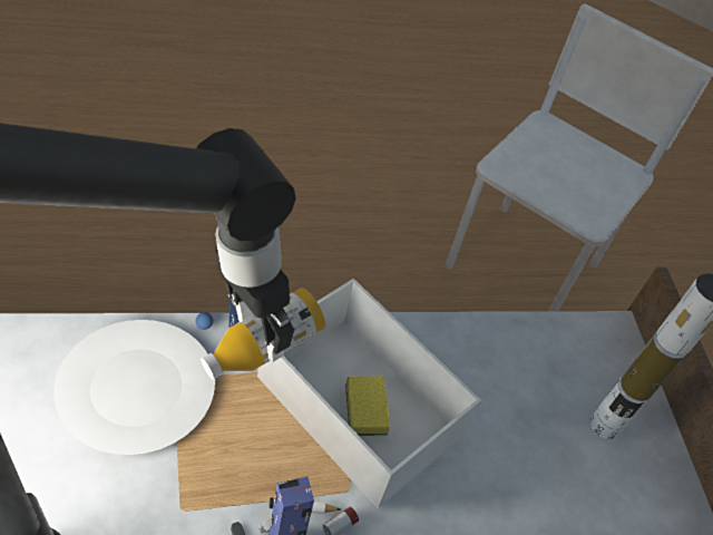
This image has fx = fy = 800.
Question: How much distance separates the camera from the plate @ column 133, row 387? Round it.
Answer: I'd say 130 cm.

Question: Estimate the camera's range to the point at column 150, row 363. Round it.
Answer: That's 133 cm.

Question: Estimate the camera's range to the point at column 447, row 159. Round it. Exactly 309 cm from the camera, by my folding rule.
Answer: The camera is 309 cm from the point at column 447, row 159.

